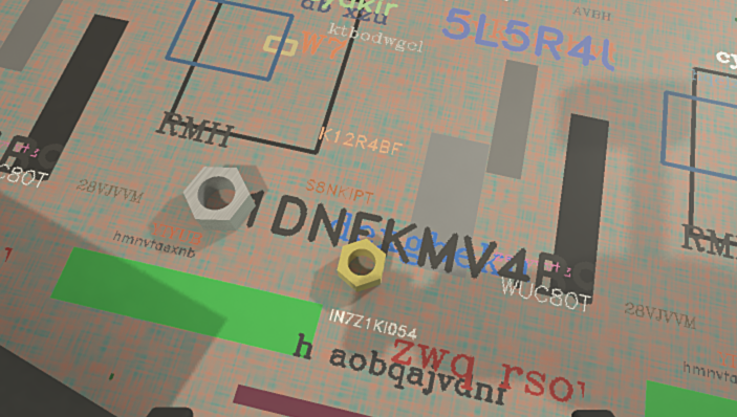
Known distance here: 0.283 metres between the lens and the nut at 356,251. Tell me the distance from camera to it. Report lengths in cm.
28.3 cm

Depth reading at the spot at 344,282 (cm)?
28.5 cm

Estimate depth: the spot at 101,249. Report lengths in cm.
29.3 cm

